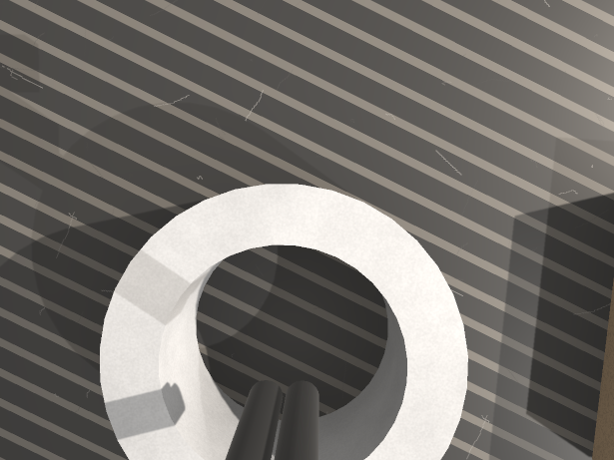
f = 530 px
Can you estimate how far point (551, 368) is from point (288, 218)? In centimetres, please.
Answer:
12.7 cm.
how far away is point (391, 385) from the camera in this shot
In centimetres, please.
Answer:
18.1 cm.
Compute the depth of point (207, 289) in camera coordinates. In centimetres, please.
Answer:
21 cm.
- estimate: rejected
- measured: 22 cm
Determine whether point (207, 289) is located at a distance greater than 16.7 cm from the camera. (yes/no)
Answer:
Yes.
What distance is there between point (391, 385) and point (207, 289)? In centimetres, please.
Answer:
8.4 cm.
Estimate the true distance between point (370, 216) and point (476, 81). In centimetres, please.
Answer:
8.5 cm.
